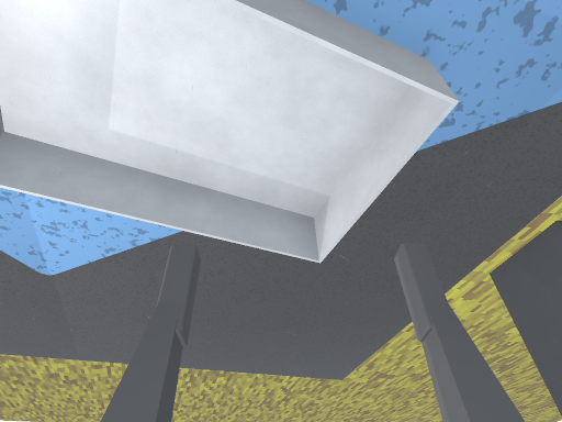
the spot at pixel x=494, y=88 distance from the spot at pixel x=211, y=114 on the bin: 22 centimeters.
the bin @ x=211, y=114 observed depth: 28 centimeters.
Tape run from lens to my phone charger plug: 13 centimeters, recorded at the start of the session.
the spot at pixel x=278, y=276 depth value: 46 centimeters.
